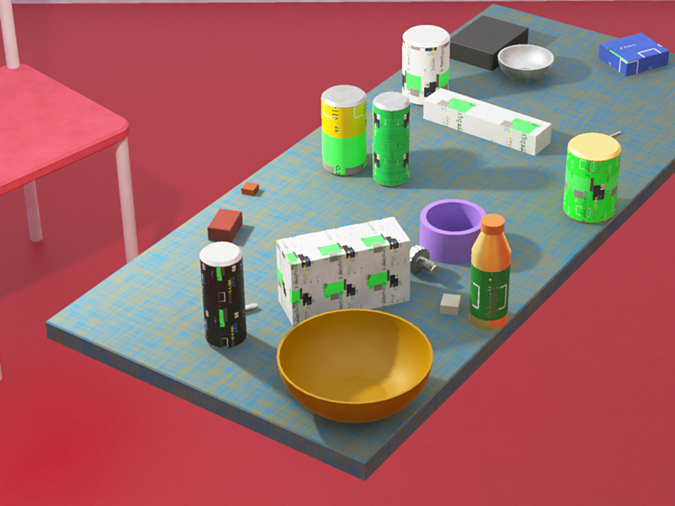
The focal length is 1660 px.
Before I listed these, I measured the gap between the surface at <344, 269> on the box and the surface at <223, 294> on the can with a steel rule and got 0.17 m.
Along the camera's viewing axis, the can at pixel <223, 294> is 2.08 m out.
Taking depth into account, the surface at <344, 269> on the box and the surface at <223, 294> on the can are 0.17 m apart.
